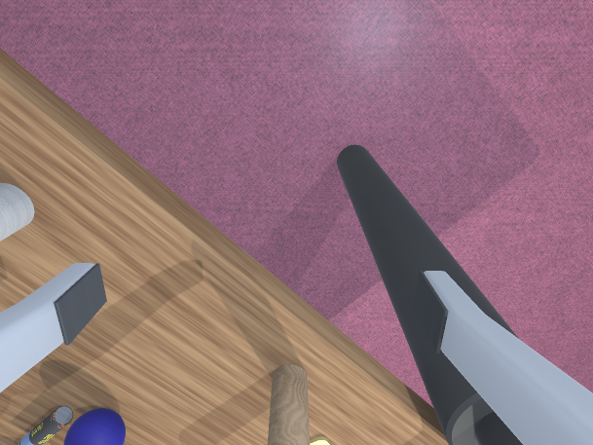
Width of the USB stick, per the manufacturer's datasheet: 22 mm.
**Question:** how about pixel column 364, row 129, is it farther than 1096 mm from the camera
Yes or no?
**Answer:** No

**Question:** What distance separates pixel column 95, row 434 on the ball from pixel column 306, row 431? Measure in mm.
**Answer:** Approximately 150 mm.

